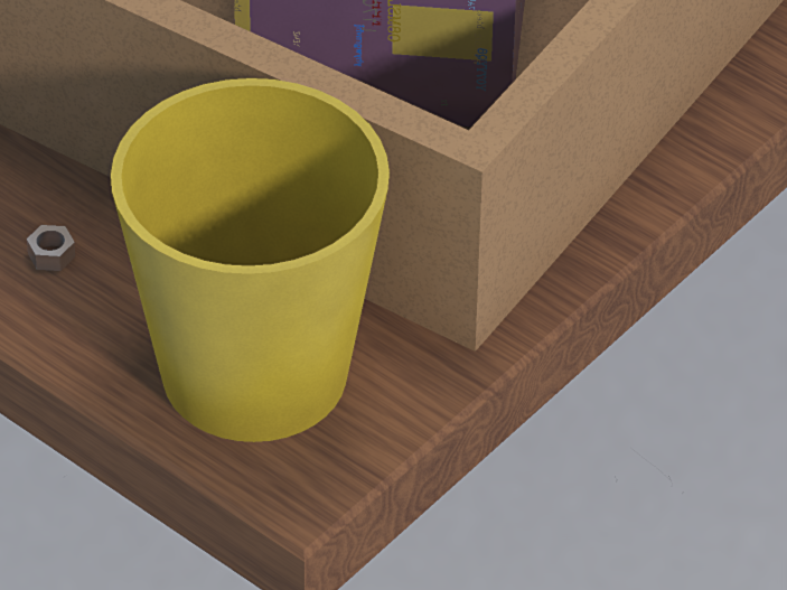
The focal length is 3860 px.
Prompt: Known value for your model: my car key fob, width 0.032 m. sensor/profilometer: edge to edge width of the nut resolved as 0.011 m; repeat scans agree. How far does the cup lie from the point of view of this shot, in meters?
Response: 0.874 m

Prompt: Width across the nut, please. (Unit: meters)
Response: 0.011 m

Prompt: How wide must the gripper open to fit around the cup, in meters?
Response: 0.055 m

